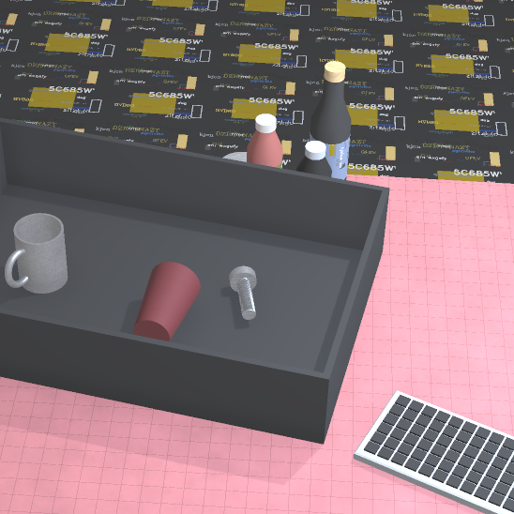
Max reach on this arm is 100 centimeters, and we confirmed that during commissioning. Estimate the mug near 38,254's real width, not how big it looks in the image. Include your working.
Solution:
Depth ≈ 199.7 cm
Edges: (12, 253), (65, 253)
Apparent size = 65 - 12 = 53 px
Focal length ≈ 1440 px
Real size = depth * apparent size / focal length = 199.7 * 53 / 1440 = 7.4 cm
